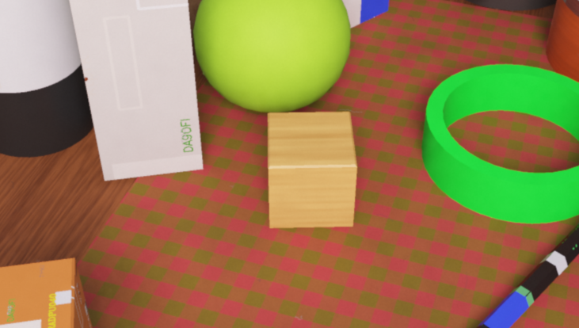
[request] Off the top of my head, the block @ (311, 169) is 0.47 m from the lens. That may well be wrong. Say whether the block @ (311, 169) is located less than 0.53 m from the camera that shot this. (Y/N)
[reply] Y
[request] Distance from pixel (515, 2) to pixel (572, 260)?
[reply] 0.21 m
